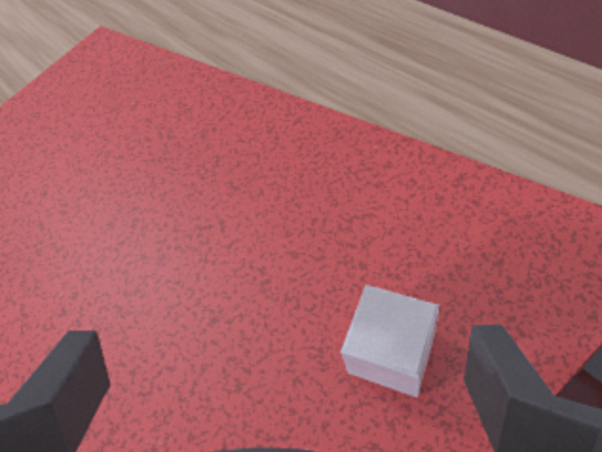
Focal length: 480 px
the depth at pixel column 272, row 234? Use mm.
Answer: 234 mm, roughly.
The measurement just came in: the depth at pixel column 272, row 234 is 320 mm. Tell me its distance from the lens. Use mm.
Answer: The answer is 320 mm.
